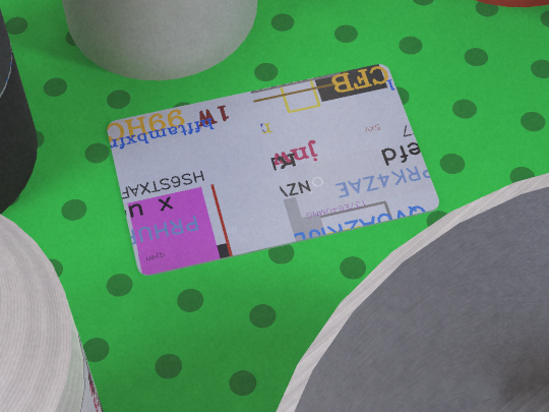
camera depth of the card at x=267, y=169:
38 centimetres
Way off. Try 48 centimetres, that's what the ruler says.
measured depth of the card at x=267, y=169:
48 centimetres
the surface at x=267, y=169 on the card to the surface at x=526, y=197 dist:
16 centimetres
